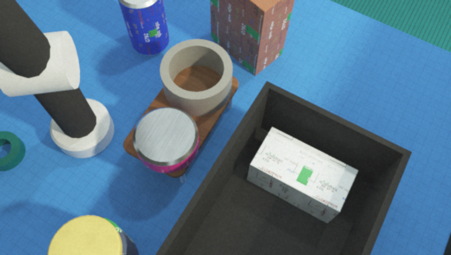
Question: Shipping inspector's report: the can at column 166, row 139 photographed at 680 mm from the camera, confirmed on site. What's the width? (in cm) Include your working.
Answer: Distance from the camera = 68.0 cm, as given
Endpoints: (137, 154), (195, 125)
Size in the image = sqrt((195 - 137)^2 + (154 - 125)^2) = 65 px
Focal length: about 400 px
Actual size = distance from the camera * size in the image / focal length = 68.0 * 65 / 400 = 11.1 cm
